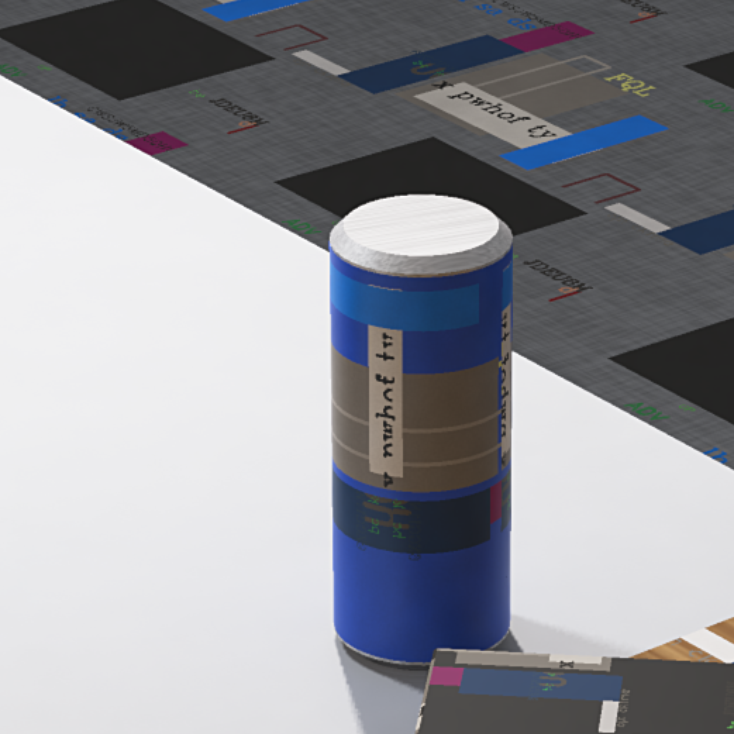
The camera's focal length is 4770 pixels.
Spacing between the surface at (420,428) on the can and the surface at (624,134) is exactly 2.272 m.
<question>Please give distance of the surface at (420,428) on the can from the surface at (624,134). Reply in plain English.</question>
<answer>That's given as 2.272 m.</answer>
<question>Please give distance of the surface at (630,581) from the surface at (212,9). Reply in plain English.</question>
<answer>I get 2.455 m.</answer>
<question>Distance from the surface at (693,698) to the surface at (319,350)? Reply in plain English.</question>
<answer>0.68 m</answer>
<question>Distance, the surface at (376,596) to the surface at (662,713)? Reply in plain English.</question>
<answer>Straight line: 0.46 m.</answer>
